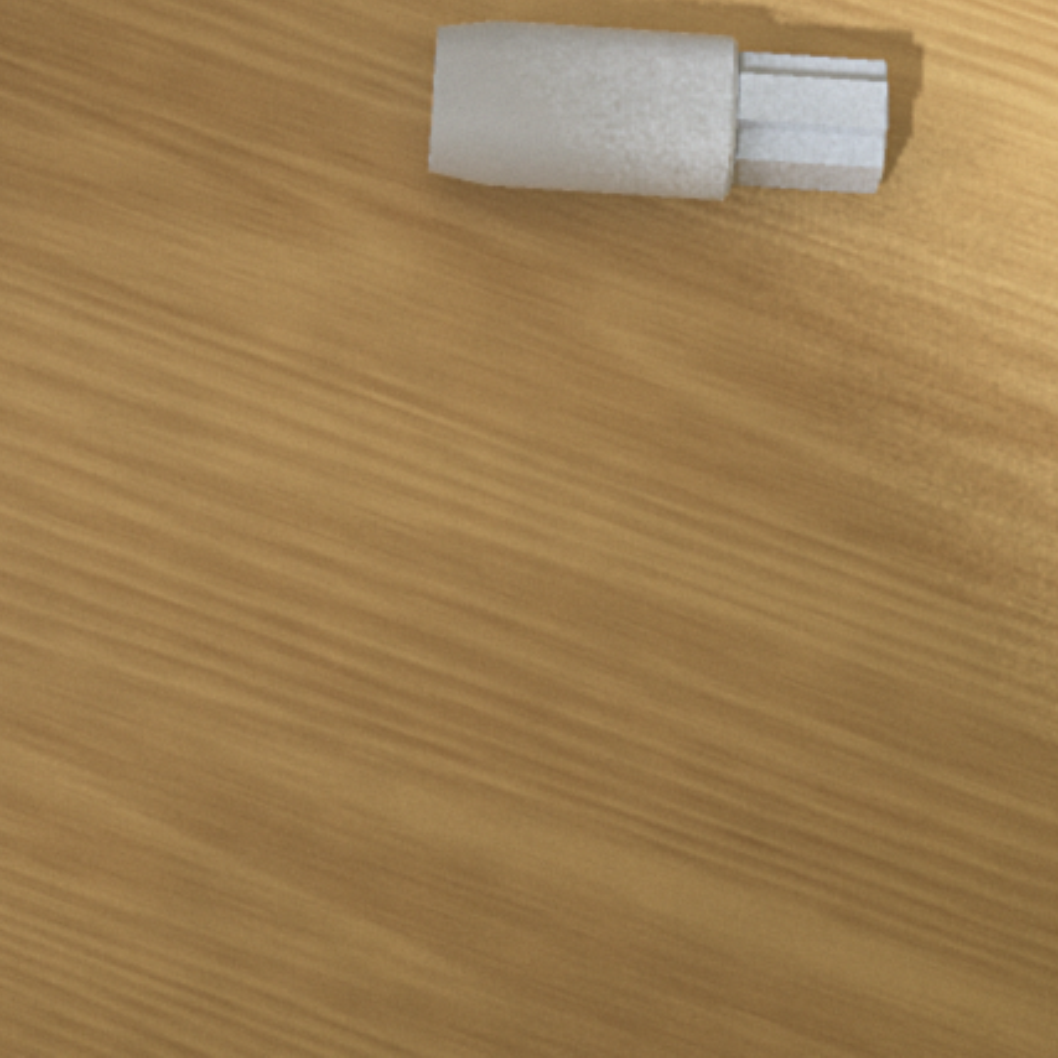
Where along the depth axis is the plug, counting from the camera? 486 mm
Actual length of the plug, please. 45 mm
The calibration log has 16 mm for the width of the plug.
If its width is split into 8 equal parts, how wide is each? 2 mm
